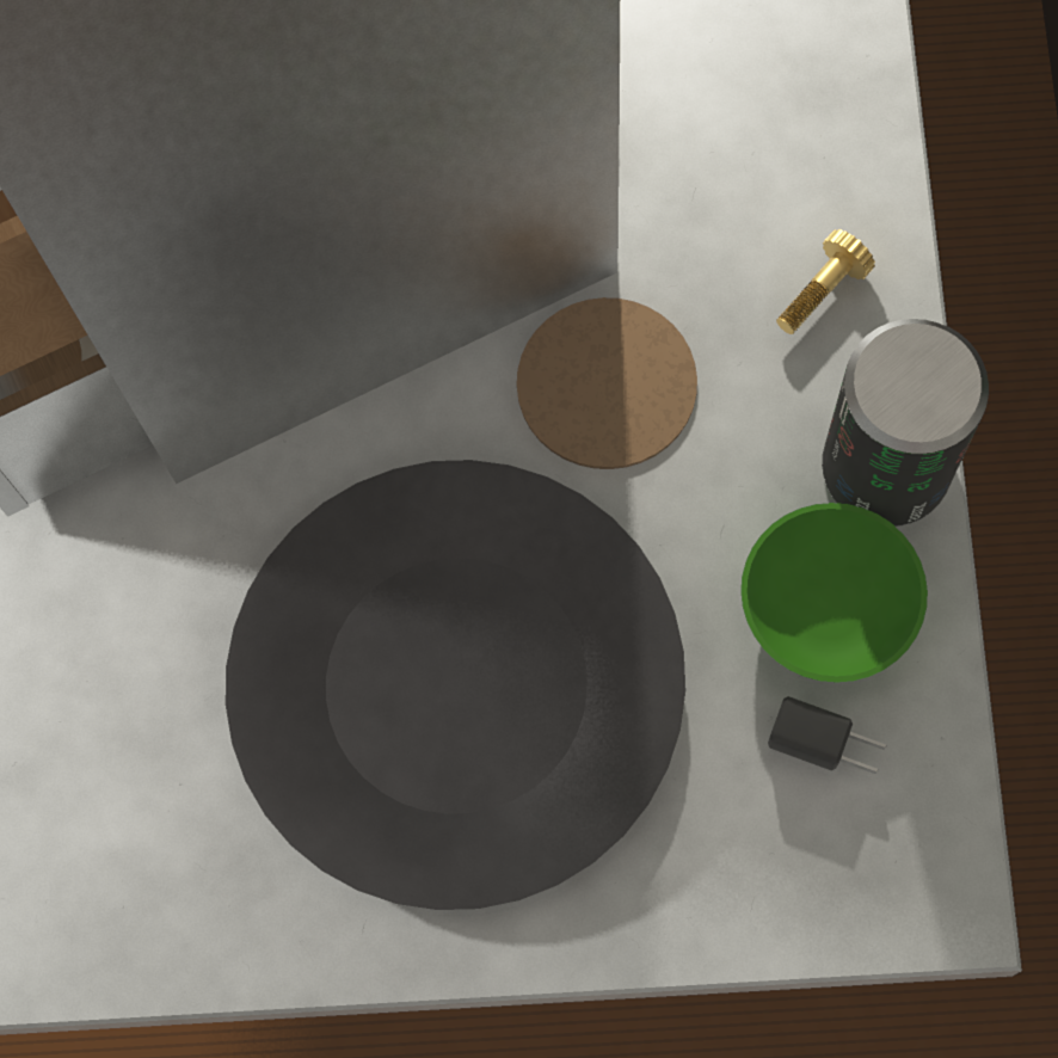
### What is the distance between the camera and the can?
It's about 102.2 cm away.

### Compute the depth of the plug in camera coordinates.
About 108.1 cm from the camera.

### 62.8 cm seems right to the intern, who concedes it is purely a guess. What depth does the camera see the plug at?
It's 108.1 cm away.

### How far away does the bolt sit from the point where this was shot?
Its depth is about 115.5 cm.

